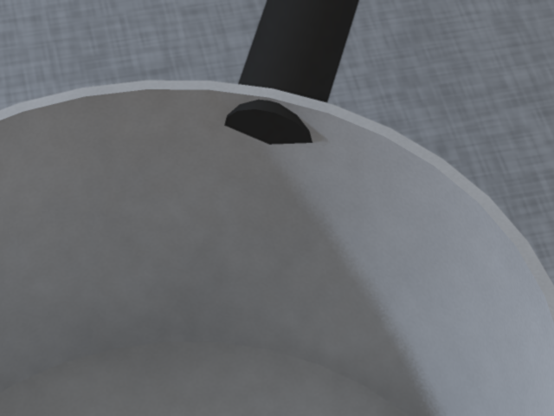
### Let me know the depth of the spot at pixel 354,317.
18.3 inches

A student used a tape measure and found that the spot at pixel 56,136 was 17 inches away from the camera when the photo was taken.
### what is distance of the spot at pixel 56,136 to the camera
17 inches

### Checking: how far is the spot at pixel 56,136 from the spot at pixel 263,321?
3.3 inches

